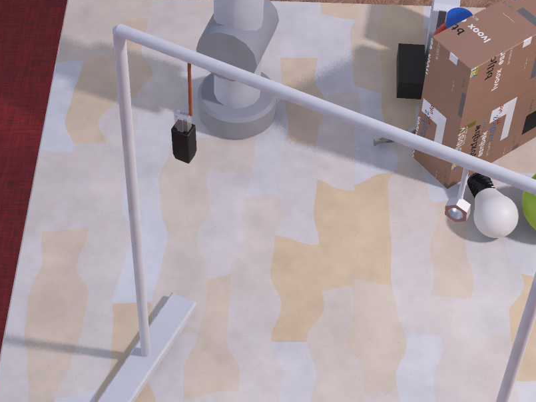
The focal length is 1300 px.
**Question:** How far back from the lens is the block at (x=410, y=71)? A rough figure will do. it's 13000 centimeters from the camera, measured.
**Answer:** About 156 centimeters, going by the photo. Is 13000 centimeters a typo?

